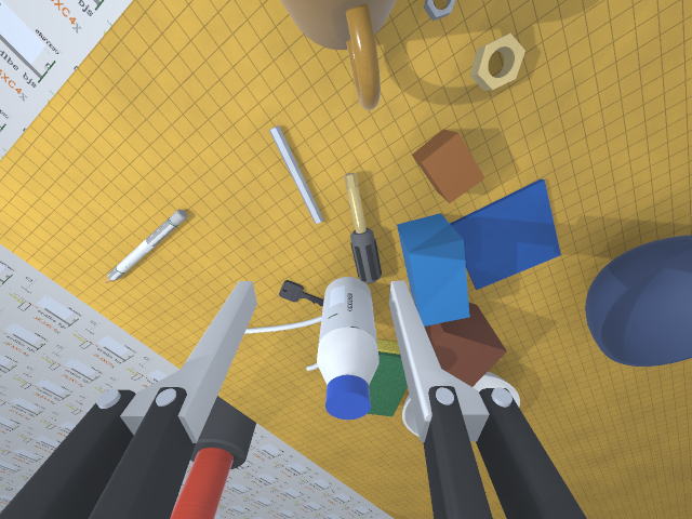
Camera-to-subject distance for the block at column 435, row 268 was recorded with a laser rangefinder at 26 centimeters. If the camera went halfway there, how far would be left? That comes to 13 centimeters.
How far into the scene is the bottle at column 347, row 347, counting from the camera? The camera is 25.1 centimeters from the bottle at column 347, row 347.
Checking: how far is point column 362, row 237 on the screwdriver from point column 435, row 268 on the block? Straight line: 8.2 centimeters.
